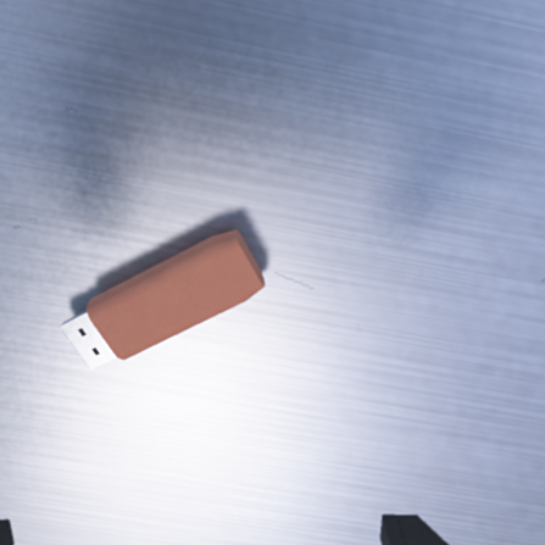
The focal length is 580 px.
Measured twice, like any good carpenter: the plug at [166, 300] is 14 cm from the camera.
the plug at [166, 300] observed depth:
14 cm
